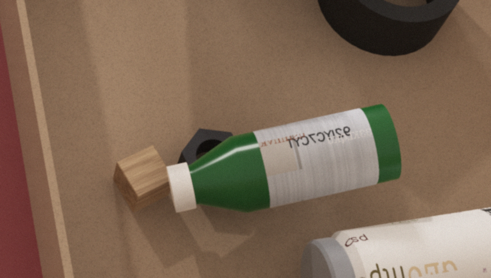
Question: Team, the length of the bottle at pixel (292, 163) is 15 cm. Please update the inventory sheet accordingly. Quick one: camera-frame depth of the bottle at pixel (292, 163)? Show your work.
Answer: Actual span = 15.0 cm, as given
Opposite edges: (171, 189), (397, 139)
Apparent span = sqrt((397 - 171)**2 + (189 - 139)**2) = 231 px
Focal length ~ 1080 px
Distance from the camera = focal length * actual span / apparent span = 1080 * 15.0 / 231 = 70.1 cm
